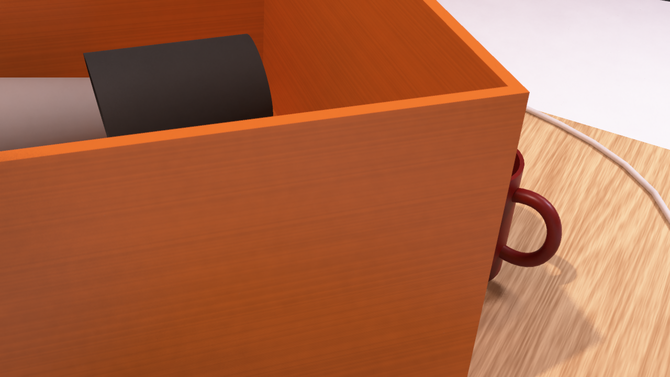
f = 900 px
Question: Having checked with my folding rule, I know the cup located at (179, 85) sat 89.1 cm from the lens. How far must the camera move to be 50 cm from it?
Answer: 39.1 cm

